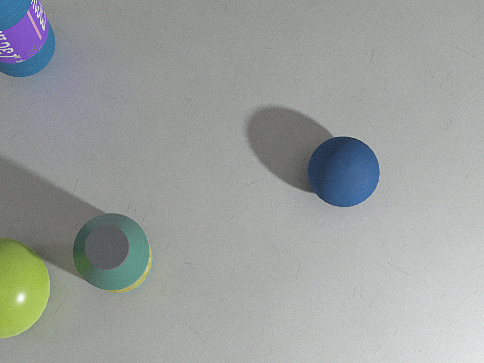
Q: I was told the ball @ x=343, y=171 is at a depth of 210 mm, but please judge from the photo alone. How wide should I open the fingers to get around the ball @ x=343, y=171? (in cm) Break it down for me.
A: Distance: about 66.4 cm
Edge pixels: (318, 146), (369, 196)
Size in the image = sqrt((369 - 318)^2 + (196 - 146)^2) = 71 px
Focal length: about 850 px
Real size = distance * size in the image / focal length = 66.4 * 71 / 850 = 5.5 cm
